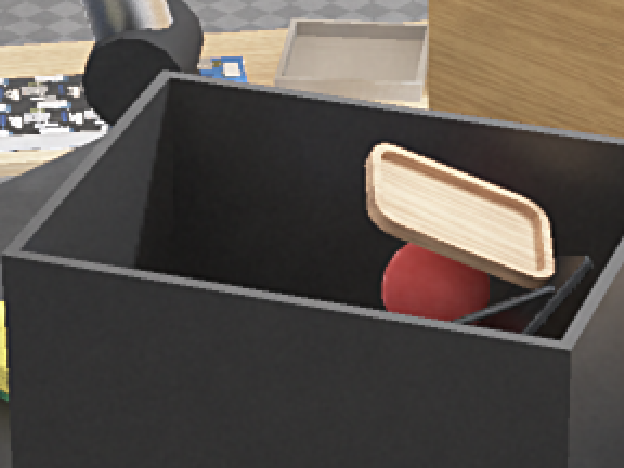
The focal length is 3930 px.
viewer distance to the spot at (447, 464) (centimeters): 261
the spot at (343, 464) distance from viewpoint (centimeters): 264
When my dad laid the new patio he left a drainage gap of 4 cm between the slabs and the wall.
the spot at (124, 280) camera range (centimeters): 264
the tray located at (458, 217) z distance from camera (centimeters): 276
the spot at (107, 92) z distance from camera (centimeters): 309
